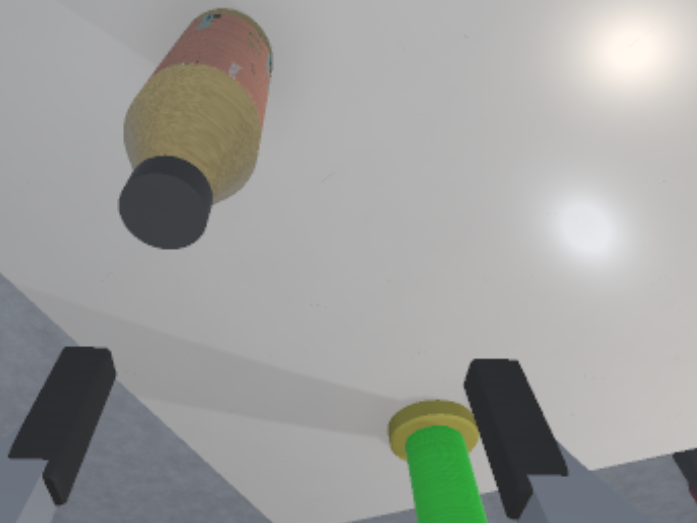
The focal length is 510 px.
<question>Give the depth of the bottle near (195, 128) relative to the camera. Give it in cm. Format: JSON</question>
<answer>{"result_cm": 18.3}</answer>
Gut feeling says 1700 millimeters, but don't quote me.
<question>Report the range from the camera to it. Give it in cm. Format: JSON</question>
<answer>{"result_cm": 18.3}</answer>
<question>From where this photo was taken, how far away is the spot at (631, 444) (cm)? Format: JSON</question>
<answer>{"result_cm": 58.2}</answer>
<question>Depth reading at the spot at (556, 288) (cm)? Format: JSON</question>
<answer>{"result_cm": 44}</answer>
